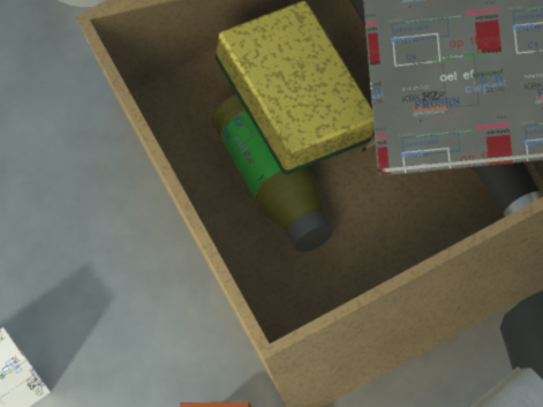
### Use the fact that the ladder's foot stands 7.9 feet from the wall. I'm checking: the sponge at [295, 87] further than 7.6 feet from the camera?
No

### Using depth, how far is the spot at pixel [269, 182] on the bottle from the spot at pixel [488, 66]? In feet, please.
0.6

